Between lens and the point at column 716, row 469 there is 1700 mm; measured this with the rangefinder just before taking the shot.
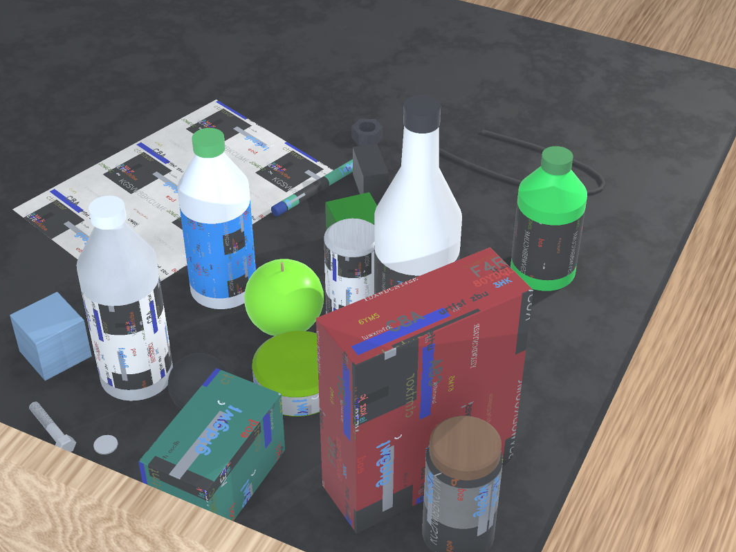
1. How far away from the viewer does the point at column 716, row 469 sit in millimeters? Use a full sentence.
The point at column 716, row 469 sits 1700 mm from the camera.
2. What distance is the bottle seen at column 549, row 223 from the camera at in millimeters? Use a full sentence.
The distance from the camera to the bottle seen at column 549, row 223 is 1097 mm.
